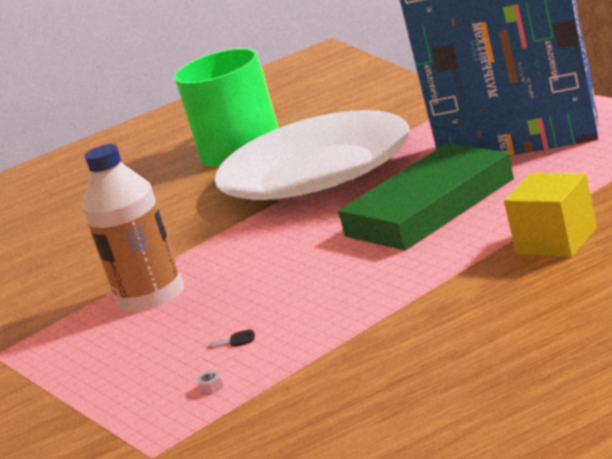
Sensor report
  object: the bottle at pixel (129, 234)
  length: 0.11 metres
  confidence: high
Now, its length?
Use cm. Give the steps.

Actual size: about 11.0 cm, as given
So the length is 11.0 cm.
